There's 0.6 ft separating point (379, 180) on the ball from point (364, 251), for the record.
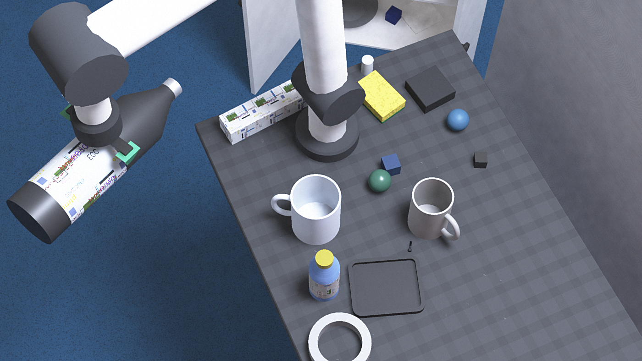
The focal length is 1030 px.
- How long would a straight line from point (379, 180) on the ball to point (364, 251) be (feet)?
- 0.6 ft
